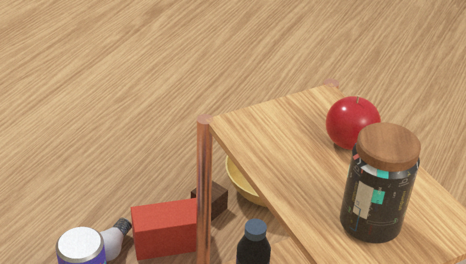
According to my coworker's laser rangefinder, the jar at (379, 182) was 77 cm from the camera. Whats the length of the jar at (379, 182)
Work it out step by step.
Depth = 77.0 cm (as stated)
Opposite edges: (362, 240), (395, 124)
Span in the image = sqrt((395 - 362)^2 + (240 - 124)^2) = 121 px
Focal length: about 680 px
Physical span = depth * span in the image / focal length = 77.0 * 121 / 680 = 13.7 cm
